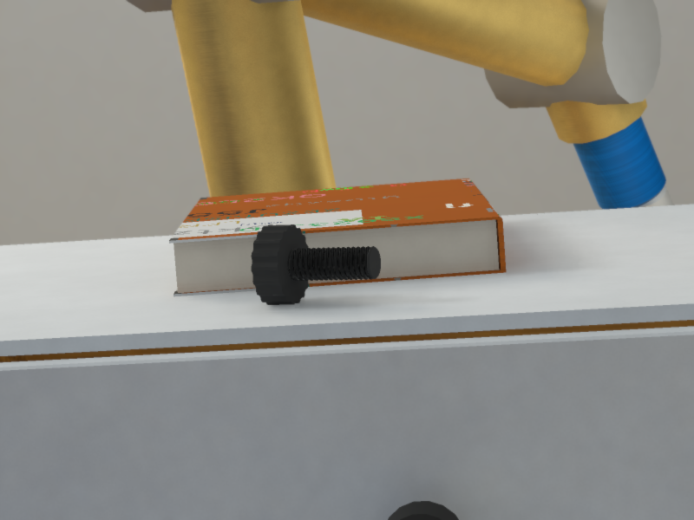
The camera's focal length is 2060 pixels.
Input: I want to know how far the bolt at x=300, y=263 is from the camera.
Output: 73.4 cm
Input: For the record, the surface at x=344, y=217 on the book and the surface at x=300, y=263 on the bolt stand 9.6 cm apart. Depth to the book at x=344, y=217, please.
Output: 82.8 cm
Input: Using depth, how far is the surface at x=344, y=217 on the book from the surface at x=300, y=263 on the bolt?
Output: 9.6 cm
